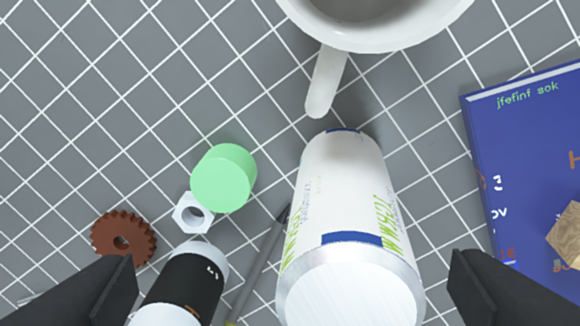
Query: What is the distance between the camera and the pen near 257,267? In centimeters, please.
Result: 29.1
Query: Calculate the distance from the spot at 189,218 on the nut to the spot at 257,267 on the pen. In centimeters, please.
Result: 6
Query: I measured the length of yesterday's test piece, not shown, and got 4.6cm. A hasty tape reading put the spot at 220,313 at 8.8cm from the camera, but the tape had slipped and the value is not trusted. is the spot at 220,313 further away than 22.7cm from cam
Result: yep
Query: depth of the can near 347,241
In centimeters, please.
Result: 13.4
